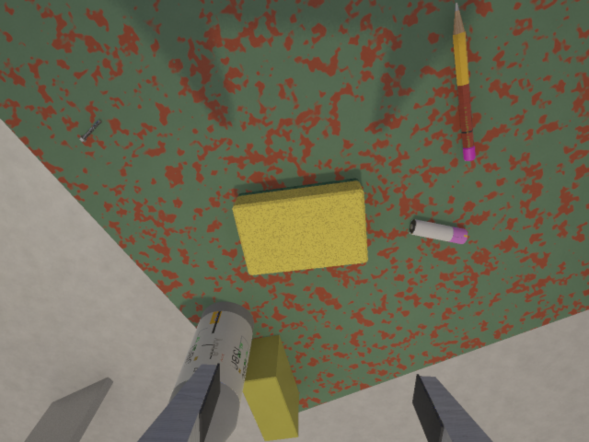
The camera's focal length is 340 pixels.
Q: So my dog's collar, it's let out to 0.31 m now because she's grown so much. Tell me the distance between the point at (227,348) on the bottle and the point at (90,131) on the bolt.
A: Going straight from the point at (227,348) on the bottle to the point at (90,131) on the bolt covers 0.224 m.
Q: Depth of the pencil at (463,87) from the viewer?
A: Measured from the camera, the pencil at (463,87) is 0.258 m away.
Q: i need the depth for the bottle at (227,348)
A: The depth at the bottle at (227,348) is 0.314 m.
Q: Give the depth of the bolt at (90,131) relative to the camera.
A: The range from the camera to the bolt at (90,131) is 0.284 m.
